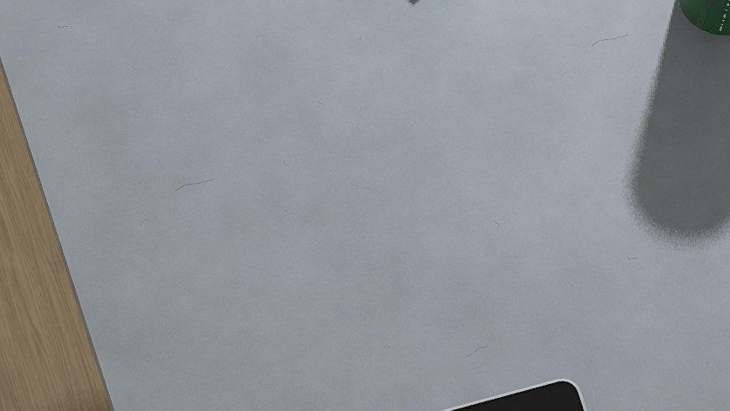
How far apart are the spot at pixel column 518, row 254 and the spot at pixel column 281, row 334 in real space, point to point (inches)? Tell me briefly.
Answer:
Roughly 5.5 inches in a straight line.
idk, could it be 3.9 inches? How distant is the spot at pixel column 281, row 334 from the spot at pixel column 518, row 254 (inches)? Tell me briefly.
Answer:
~5.5 inches
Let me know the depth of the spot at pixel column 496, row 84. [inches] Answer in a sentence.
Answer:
The camera is 39 inches from the spot at pixel column 496, row 84.
